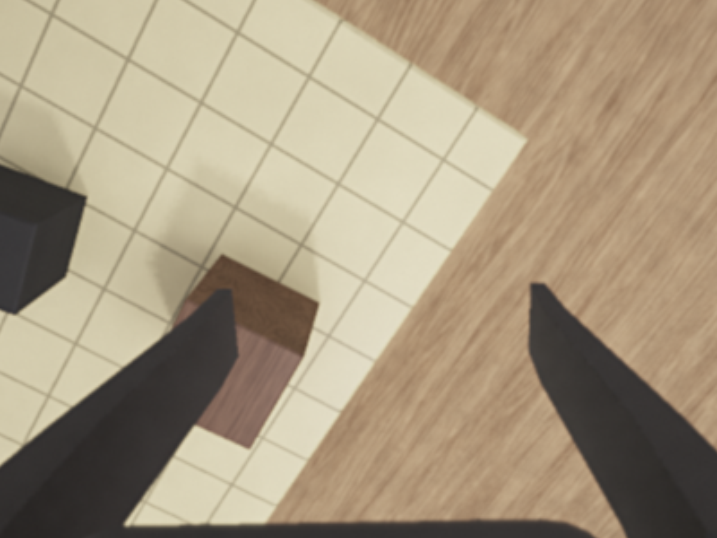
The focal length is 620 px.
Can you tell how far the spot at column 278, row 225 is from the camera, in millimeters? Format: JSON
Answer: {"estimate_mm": 356}
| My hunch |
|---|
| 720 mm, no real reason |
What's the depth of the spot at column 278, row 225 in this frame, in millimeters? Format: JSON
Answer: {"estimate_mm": 356}
